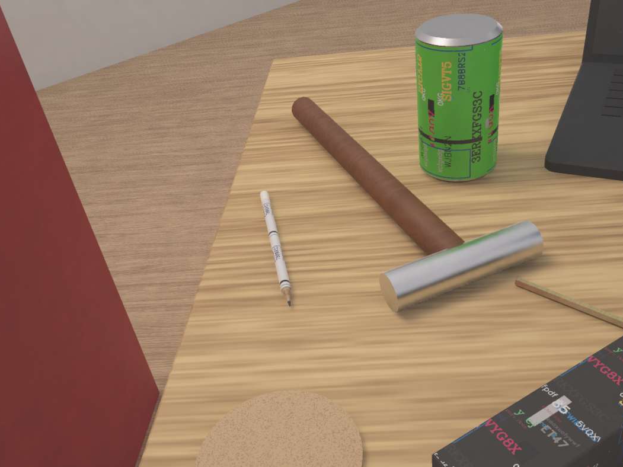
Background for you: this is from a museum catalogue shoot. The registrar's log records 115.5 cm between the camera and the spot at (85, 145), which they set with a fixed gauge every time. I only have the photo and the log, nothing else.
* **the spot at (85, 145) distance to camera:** 115.5 cm
